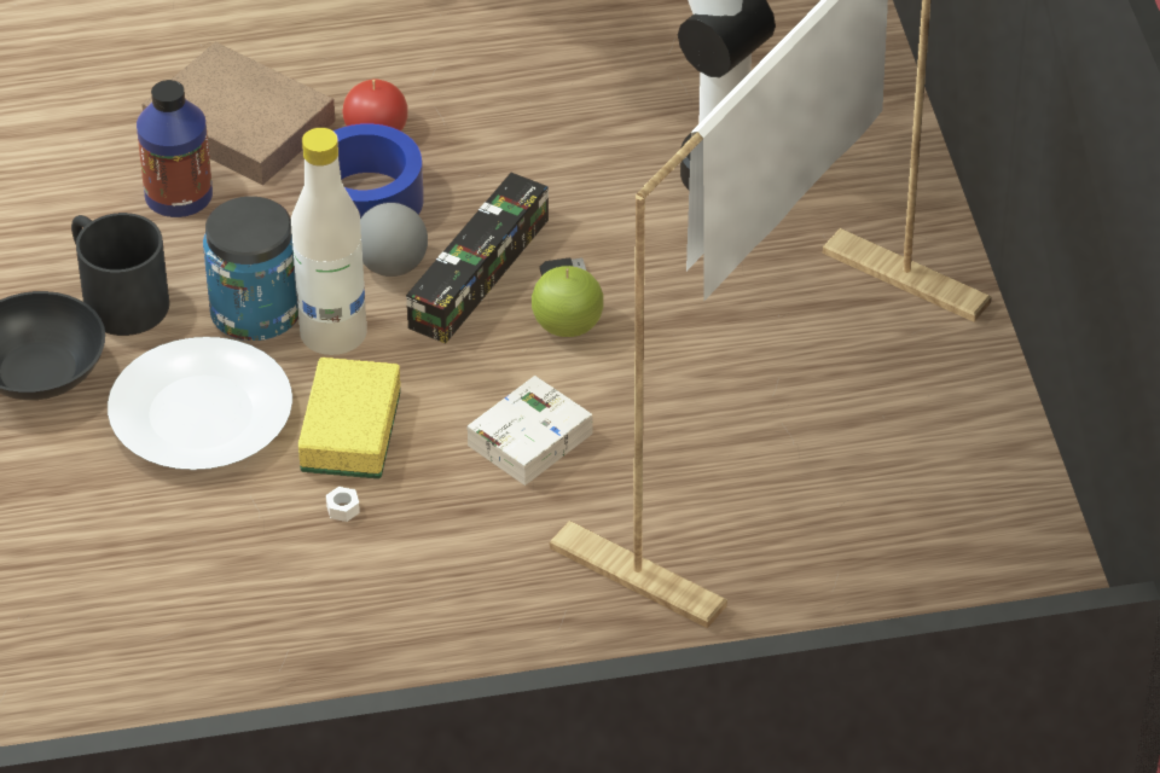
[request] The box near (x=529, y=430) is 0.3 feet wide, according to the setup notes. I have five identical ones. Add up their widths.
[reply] 1.5 feet
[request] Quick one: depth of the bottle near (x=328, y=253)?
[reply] about 11.4 feet
